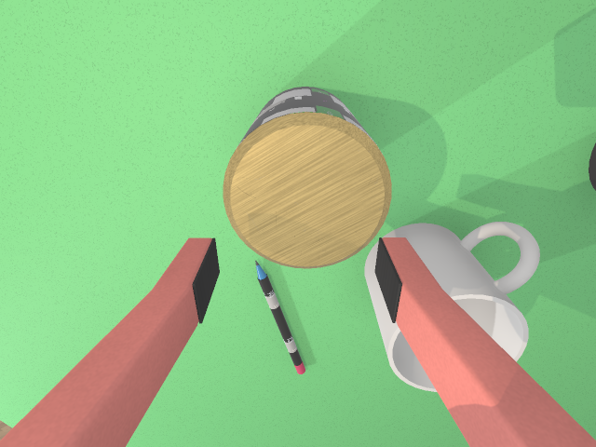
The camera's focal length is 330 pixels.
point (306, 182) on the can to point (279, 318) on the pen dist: 0.201 m
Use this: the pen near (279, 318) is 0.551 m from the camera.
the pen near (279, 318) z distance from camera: 0.551 m
